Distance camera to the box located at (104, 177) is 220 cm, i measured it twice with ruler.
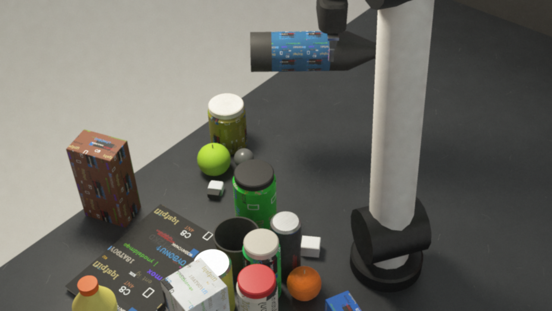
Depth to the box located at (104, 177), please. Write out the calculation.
Distance from the camera = 220.0 cm (as stated)
There's nothing to calculate: the depth is 220.0 cm.
